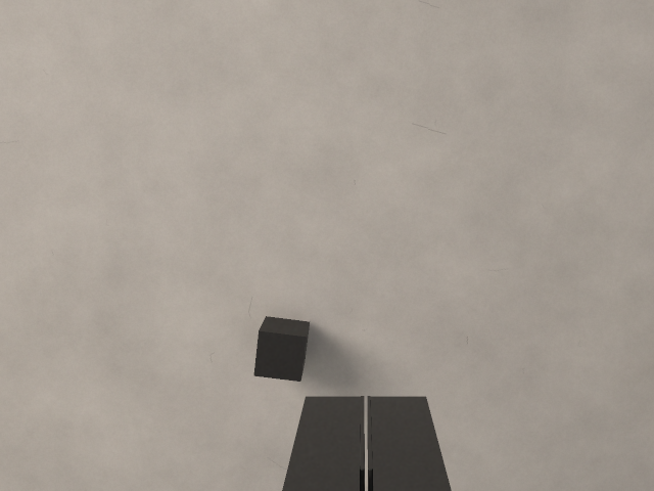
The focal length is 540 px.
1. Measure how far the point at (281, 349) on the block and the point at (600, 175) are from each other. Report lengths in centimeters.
About 21.2 cm
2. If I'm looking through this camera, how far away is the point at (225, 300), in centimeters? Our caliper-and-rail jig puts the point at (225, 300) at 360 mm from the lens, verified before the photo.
36 cm
